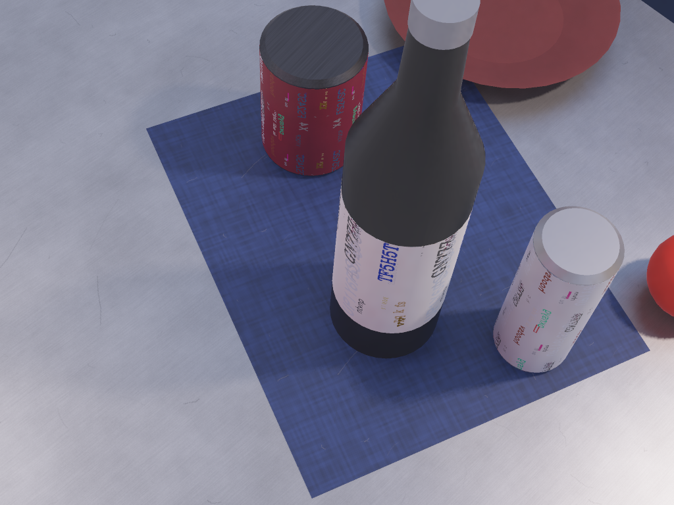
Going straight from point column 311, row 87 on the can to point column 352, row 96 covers 3.8 centimeters.
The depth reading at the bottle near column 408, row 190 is 50.7 centimeters.
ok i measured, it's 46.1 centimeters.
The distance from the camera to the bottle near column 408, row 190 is 46.1 centimeters.
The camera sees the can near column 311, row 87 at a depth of 59.5 centimeters.
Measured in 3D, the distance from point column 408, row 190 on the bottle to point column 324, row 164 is 21 centimeters.
